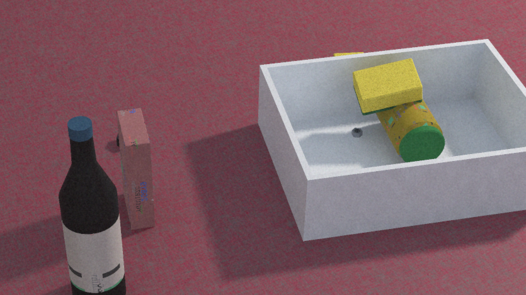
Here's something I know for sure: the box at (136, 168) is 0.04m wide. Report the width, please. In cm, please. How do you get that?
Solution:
Actual size: about 4.0 cm (from the question)
Answer: 4.0 cm
